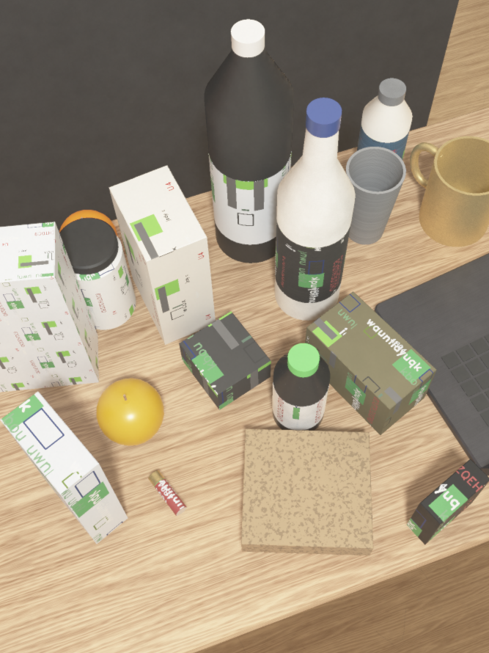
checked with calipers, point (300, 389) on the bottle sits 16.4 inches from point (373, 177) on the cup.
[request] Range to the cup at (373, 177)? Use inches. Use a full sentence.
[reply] The distance from the camera to the cup at (373, 177) is 52 inches.
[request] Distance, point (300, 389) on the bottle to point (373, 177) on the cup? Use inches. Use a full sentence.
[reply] The direct distance between point (300, 389) on the bottle and point (373, 177) on the cup works out to 16.4 inches.
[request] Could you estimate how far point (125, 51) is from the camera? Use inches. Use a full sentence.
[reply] Relative to the camera, point (125, 51) sits at a depth of 63.1 inches.
